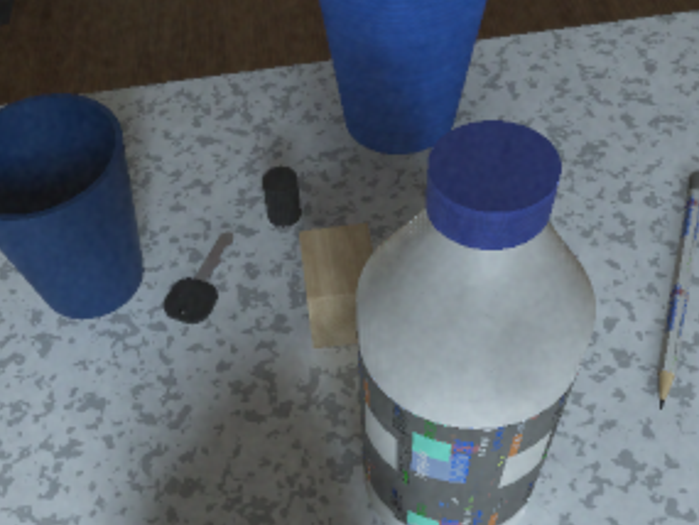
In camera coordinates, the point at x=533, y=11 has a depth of 75.3 inches.
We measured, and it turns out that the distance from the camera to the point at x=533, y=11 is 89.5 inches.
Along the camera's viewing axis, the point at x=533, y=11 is 89.5 inches out.
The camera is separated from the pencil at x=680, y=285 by 17.5 inches.
